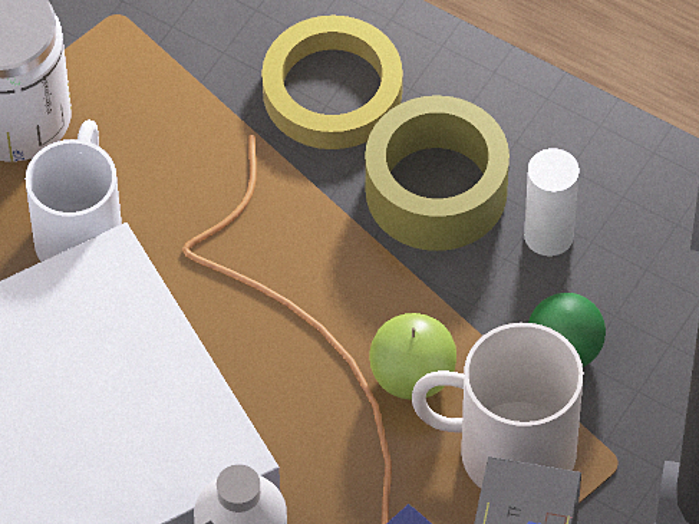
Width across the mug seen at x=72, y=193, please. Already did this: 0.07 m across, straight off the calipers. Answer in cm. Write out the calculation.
True size = 7.0 cm (from the question)
No estimate is needed, so the answer is 7.0 cm.
